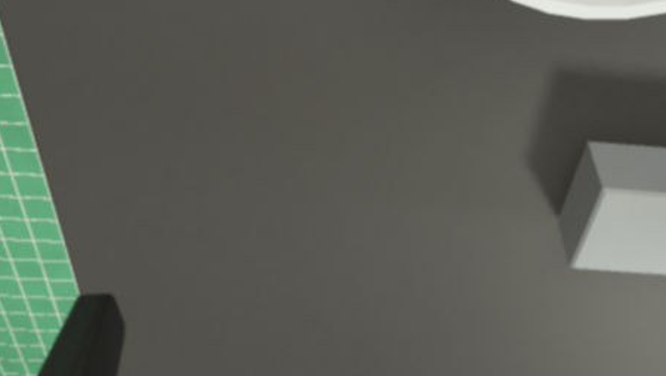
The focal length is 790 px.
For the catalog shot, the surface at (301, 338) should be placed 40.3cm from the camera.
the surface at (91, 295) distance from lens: 12.7cm.
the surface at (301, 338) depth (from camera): 32.1cm.
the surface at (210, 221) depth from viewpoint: 27.7cm.
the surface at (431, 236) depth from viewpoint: 27.9cm.
